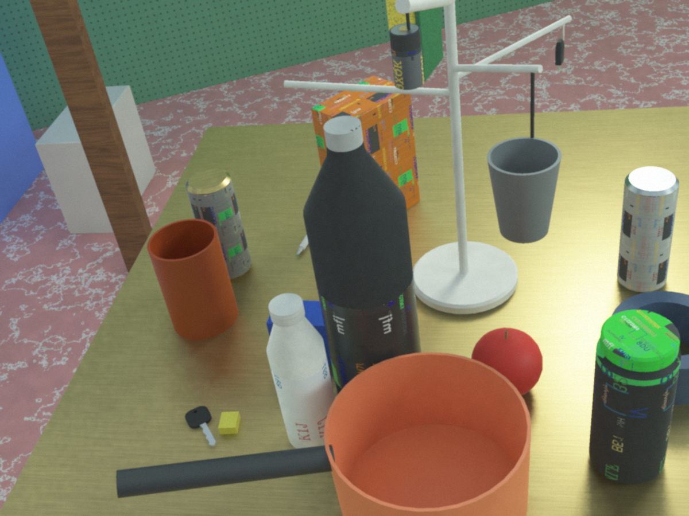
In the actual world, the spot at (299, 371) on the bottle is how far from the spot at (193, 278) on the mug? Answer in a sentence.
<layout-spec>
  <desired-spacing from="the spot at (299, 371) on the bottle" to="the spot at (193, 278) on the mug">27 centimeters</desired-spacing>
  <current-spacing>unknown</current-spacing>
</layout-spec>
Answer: Going straight from the spot at (299, 371) on the bottle to the spot at (193, 278) on the mug covers 21.8 centimeters.
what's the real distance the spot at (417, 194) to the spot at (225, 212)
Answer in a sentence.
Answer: The 3D distance between the spot at (417, 194) and the spot at (225, 212) comes to 27.1 centimeters.
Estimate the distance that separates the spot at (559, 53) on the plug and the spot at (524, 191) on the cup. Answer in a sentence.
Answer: The straight-line distance between the spot at (559, 53) on the plug and the spot at (524, 191) on the cup is 19.7 centimeters.
